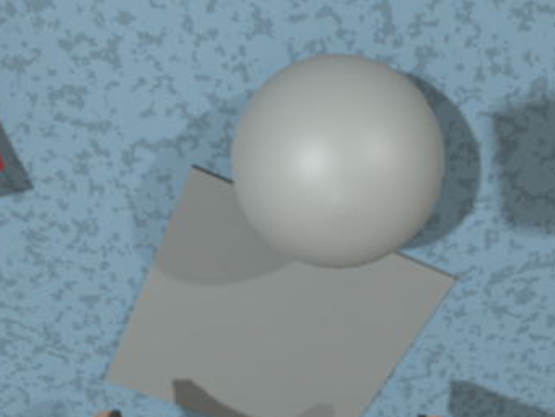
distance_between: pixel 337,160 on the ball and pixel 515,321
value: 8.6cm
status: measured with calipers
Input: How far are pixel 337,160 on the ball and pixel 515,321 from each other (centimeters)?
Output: 8.6
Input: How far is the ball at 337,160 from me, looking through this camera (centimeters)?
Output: 10
